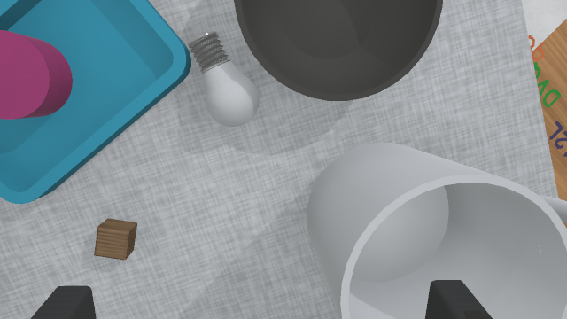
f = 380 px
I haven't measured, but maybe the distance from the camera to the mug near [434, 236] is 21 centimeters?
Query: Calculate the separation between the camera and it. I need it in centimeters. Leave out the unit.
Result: 23.7
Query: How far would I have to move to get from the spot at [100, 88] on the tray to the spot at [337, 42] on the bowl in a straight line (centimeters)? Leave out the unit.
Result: 13.4
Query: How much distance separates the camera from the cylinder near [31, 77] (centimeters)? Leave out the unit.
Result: 18.4
